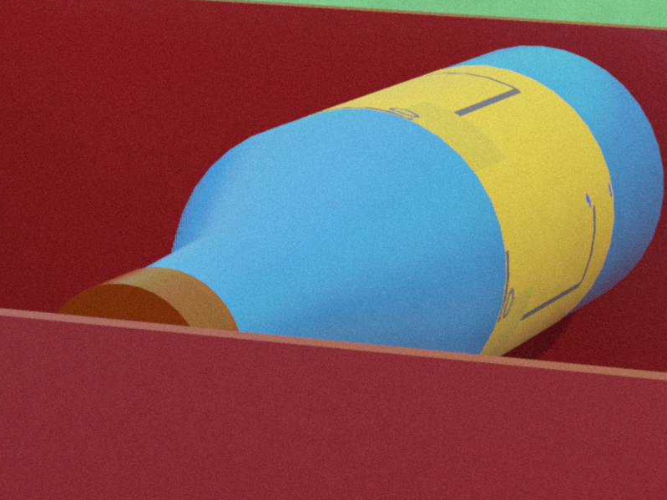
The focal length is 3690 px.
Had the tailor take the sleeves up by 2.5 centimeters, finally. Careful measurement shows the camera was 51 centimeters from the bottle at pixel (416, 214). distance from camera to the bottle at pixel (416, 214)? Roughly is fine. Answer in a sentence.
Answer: That's 51 centimeters.
